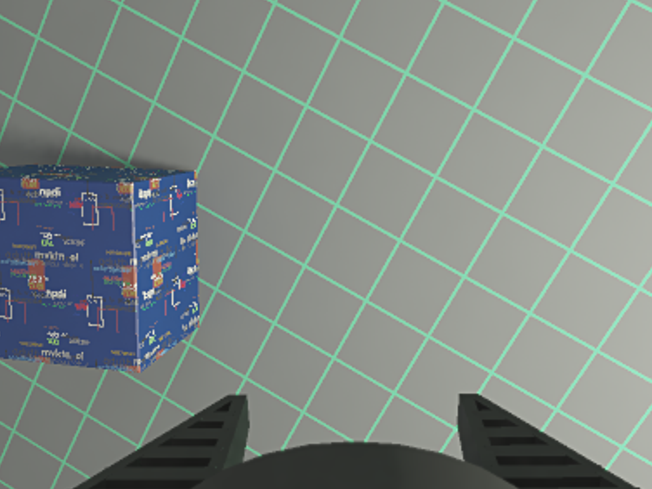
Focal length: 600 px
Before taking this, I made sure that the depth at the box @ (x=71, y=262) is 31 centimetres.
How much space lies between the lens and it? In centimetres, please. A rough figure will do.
31 centimetres.
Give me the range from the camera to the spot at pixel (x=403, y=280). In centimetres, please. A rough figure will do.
35 centimetres.
